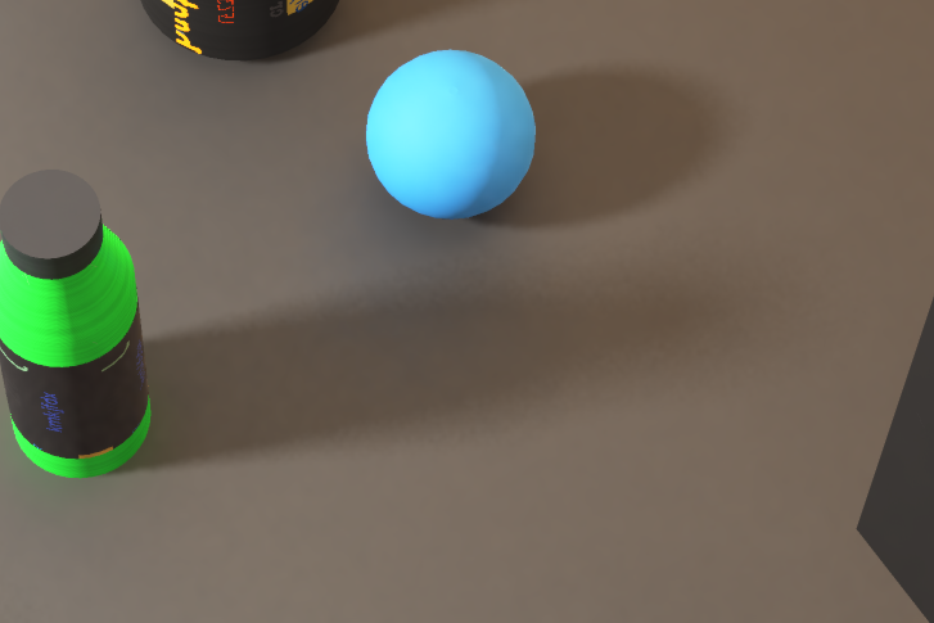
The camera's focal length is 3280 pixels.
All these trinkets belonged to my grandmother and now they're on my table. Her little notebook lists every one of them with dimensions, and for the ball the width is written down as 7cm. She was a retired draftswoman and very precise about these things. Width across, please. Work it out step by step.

Real size = 7.0 cm (your figure)
Answer: 7.0 cm
